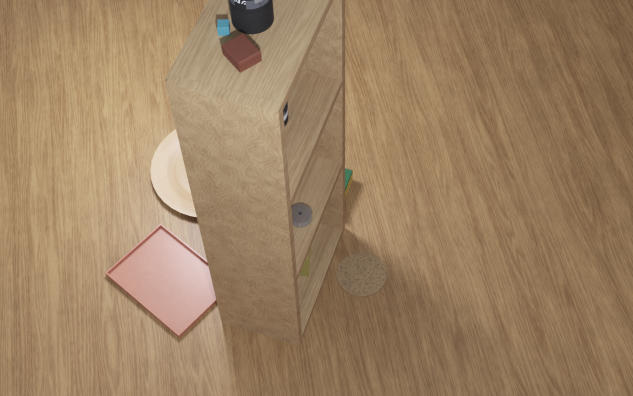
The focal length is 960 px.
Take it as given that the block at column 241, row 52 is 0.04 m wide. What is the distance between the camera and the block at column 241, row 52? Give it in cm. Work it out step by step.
Real size ≈ 4.0 cm (from the question)
Endpoints: (228, 60), (254, 45)
Size in the image = √((254 − 228)² + (60 − 45)²) = 30 px
Distance from the camera = focal length × real size / size in the image = 960 × 4.0 / 30 = 128.0 cm
